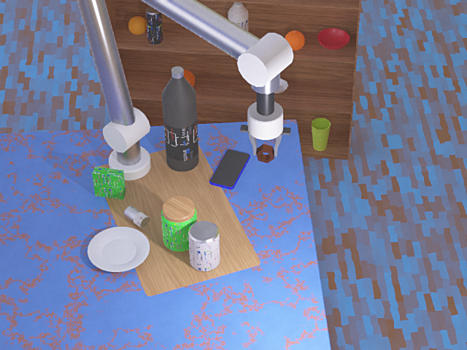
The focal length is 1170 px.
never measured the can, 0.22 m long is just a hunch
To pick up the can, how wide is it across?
0.07 m
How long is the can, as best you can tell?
0.12 m
